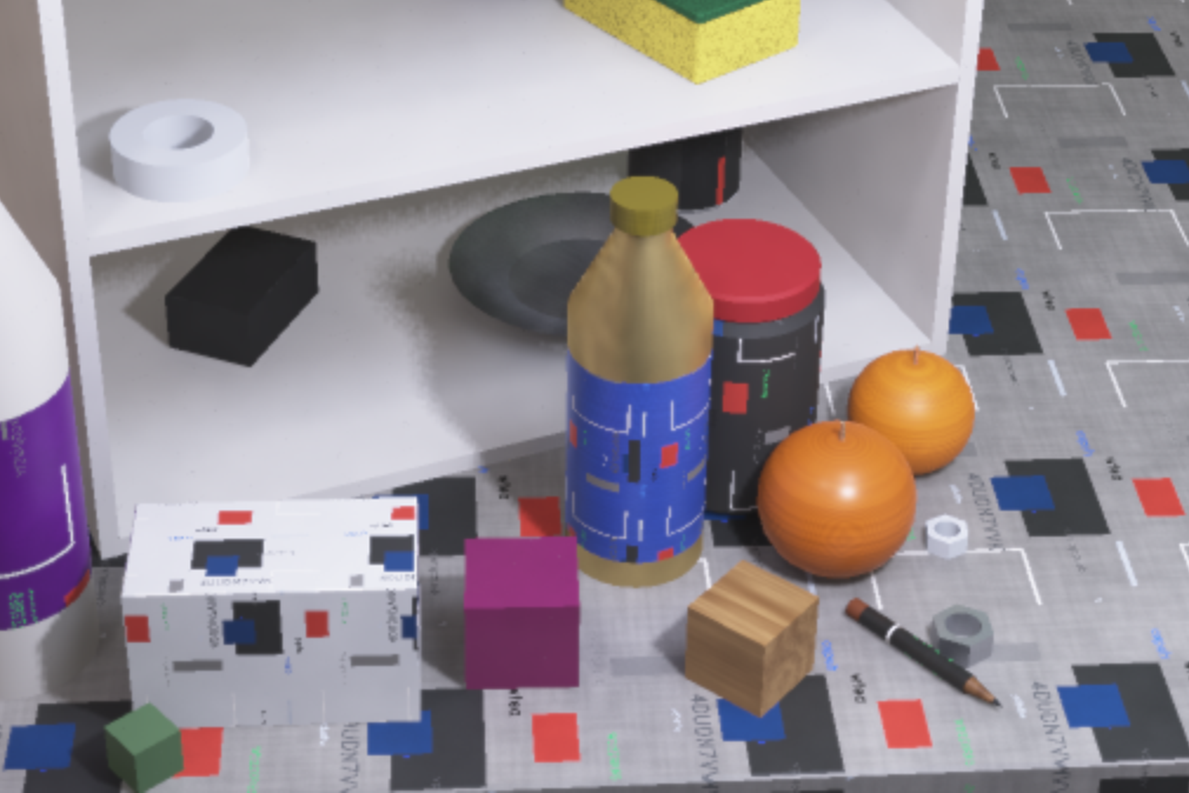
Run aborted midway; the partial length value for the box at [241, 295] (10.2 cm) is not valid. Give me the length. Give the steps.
Depth: about 134.6 cm
Edges: (186, 352), (301, 237)
Apparent size = sqrt((301 - 186)^2 + (352 - 237)^2) = 163 px
Focal length: about 2530 px
True size = depth * apparent size / focal length = 134.6 * 163 / 2530 = 8.7 cm
